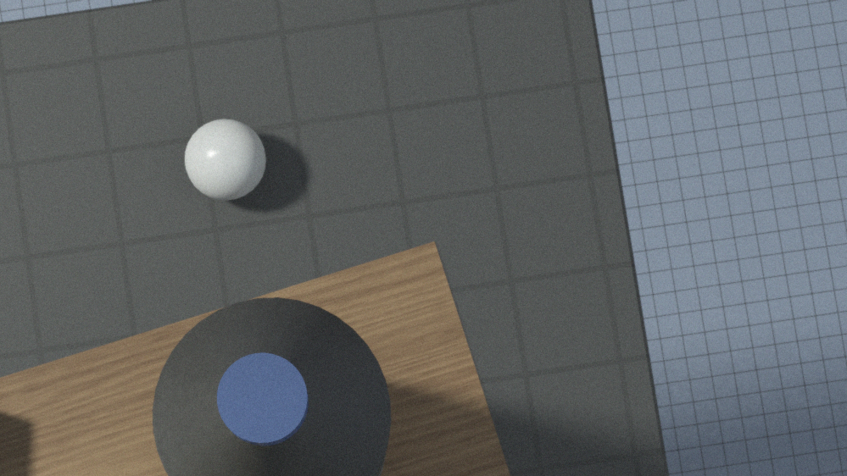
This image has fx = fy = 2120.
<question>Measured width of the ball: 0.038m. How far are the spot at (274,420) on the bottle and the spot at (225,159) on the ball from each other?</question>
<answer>Approximately 0.312m</answer>
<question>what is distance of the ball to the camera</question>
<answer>Approximately 0.994m</answer>
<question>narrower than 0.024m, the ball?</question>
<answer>No</answer>
